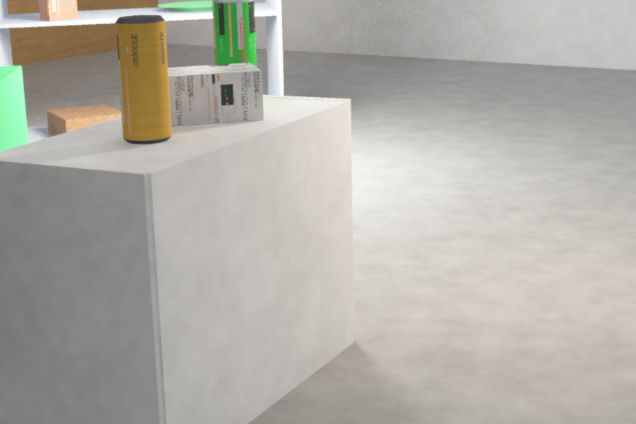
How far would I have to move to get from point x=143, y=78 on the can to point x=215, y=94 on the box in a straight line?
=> 14cm or so.
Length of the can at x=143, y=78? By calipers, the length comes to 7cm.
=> 7cm end to end.
